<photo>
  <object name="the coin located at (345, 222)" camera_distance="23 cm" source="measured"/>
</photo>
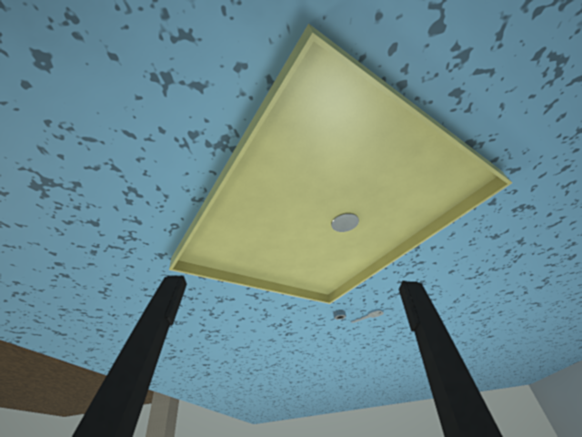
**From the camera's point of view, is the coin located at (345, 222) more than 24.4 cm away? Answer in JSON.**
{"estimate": false}

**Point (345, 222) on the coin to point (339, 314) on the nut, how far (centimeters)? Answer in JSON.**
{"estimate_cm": 17.9}

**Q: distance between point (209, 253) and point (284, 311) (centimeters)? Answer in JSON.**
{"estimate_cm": 15.2}

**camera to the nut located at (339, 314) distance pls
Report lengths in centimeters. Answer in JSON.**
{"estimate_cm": 36.4}

